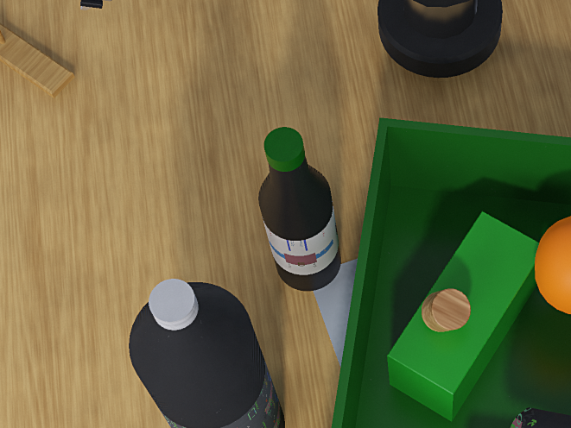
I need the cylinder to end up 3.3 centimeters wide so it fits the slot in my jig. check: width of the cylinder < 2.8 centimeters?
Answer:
No
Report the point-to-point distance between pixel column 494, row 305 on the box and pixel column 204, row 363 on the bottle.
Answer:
Roughly 29.2 centimeters
